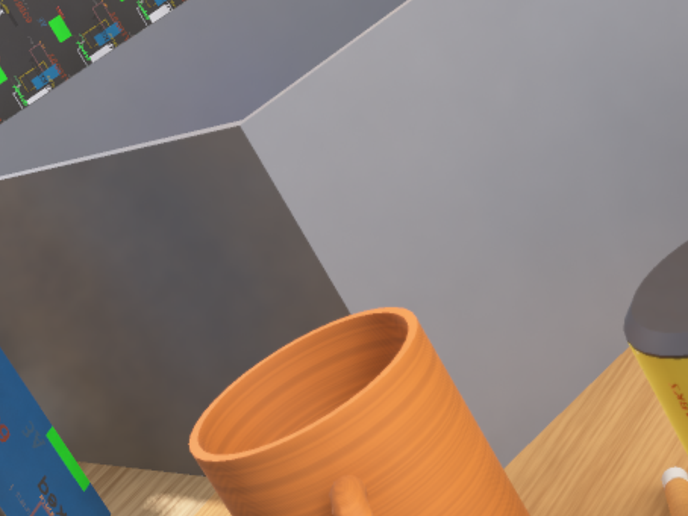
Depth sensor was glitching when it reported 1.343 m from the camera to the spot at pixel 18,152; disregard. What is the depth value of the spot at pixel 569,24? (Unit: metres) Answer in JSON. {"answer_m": 0.678}
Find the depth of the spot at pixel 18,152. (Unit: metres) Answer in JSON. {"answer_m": 0.966}
